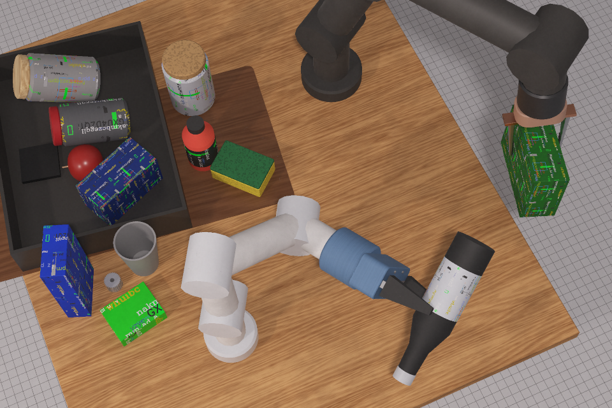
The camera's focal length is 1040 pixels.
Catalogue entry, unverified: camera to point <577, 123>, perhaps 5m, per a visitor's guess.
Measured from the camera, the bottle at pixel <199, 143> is 1.79m away.
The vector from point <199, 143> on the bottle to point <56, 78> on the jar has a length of 0.27m.
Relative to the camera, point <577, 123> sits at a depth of 2.7m.
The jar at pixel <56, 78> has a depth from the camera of 1.79m.
